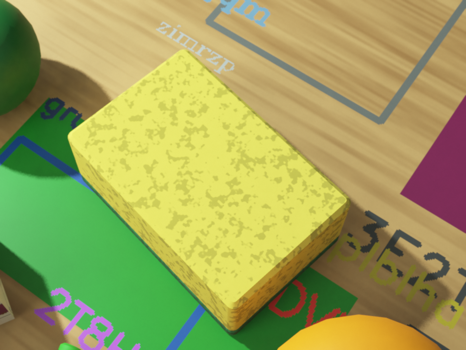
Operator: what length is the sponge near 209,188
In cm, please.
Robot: Estimated 10.7 centimeters.
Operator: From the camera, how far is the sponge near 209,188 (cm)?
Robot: Roughly 31.2 centimeters.
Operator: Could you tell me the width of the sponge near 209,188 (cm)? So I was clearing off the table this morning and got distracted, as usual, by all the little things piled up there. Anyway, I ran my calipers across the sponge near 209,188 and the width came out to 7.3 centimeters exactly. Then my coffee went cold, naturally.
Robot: 7.3 centimeters wide.
